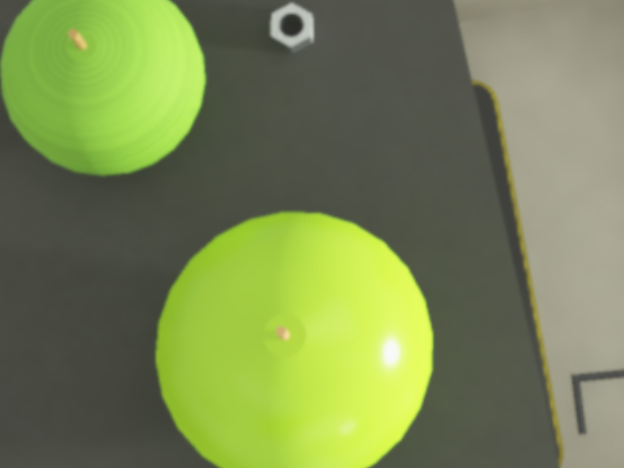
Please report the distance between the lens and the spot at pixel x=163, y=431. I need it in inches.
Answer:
It's roughly 15.6 inches from the lens.
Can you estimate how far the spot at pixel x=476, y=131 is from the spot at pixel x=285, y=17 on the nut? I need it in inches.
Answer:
~2.8 inches
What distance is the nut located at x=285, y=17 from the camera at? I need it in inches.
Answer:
Its depth is about 16.3 inches.
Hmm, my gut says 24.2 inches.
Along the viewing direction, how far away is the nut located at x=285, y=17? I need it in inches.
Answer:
That's 16.3 inches.
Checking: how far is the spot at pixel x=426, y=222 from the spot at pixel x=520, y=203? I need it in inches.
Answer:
Around 4.2 inches.
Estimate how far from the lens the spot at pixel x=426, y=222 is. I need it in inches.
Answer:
It's about 15.9 inches away.
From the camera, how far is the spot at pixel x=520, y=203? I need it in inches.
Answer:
Estimated at 19.7 inches.
